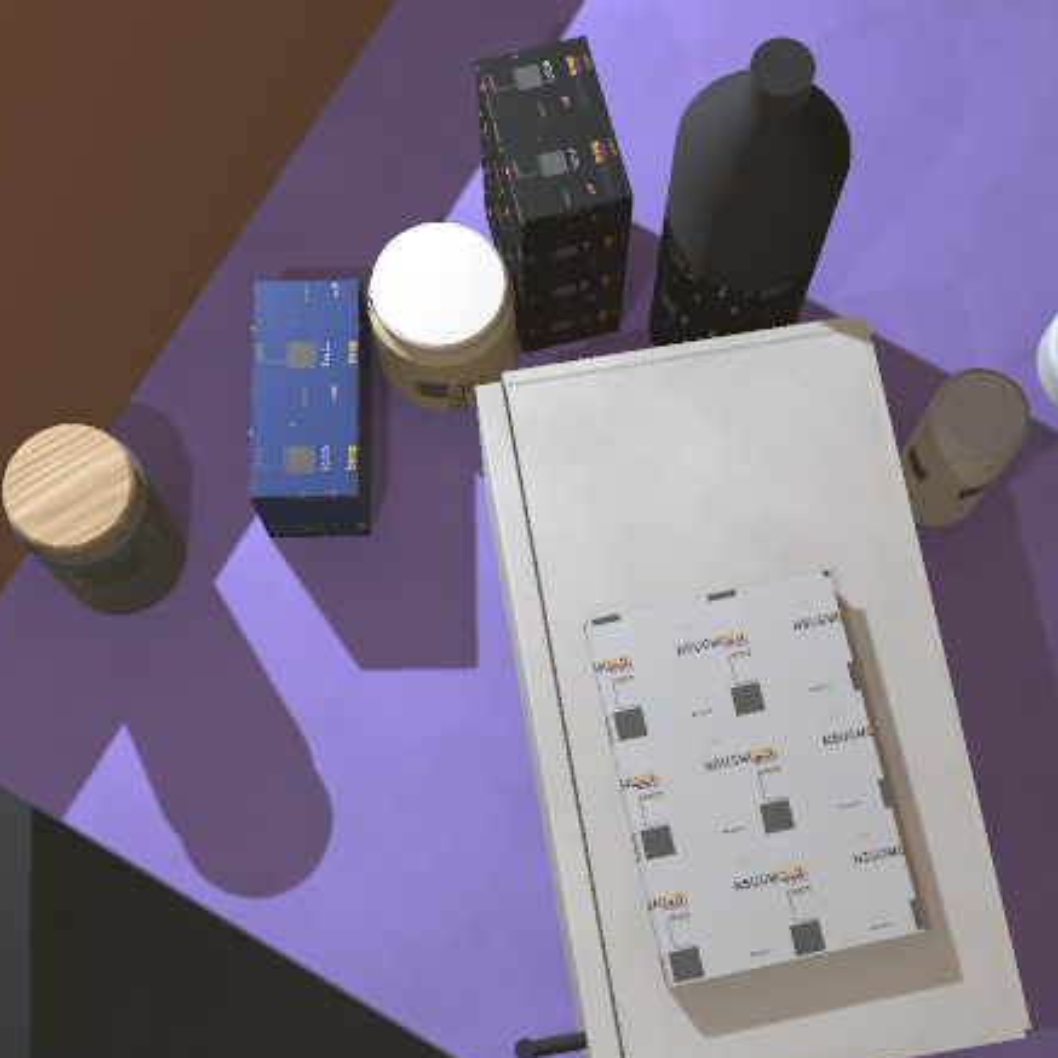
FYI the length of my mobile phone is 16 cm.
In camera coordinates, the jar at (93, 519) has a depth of 99.1 cm.
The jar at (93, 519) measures 7.3 cm across.
